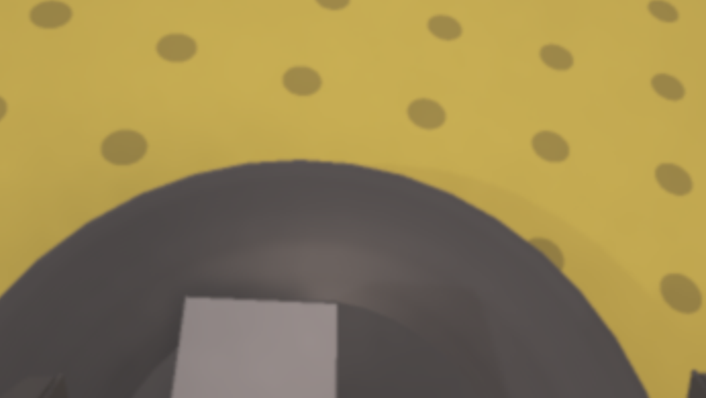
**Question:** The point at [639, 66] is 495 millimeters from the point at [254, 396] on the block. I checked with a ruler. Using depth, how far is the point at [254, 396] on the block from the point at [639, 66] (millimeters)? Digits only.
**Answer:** 495

